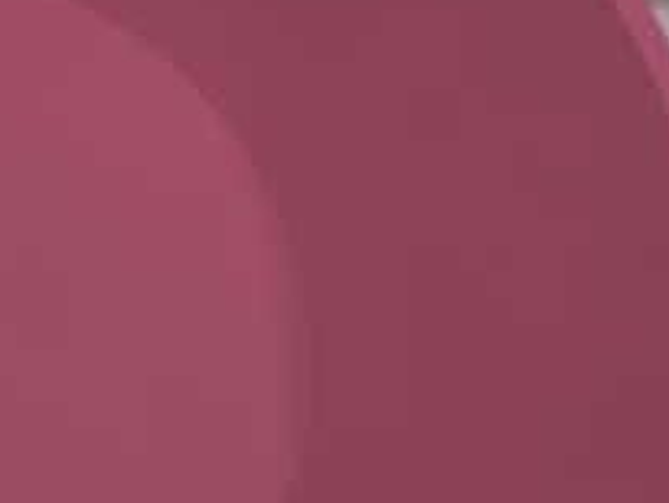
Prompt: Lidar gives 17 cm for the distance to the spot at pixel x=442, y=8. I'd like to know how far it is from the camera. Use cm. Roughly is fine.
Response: 17 cm

